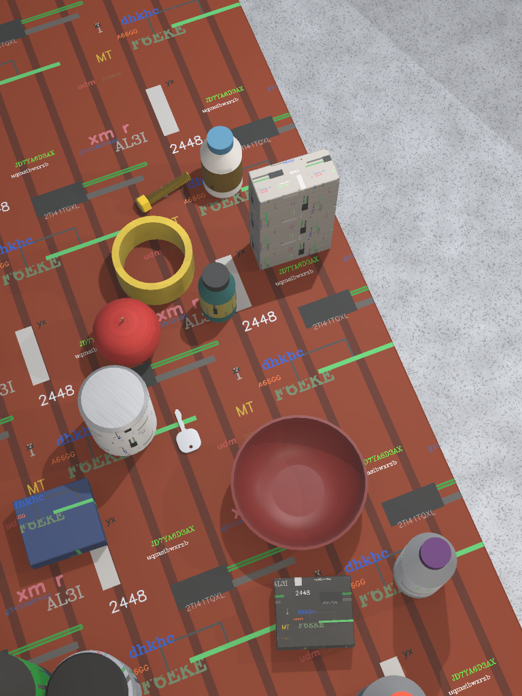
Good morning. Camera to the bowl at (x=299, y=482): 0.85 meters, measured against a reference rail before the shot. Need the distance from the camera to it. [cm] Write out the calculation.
Distance = 85.0 cm (as stated)
There's nothing to calculate: the depth is 85.0 cm.
